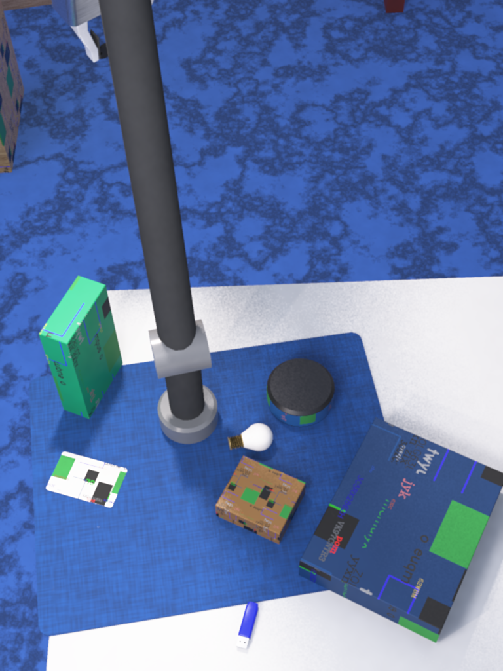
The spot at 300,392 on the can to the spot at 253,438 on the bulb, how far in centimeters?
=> My estimate is 8.6 centimetres.
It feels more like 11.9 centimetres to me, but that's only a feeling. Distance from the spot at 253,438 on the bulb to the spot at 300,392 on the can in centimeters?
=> Straight line: 8.6 centimetres.
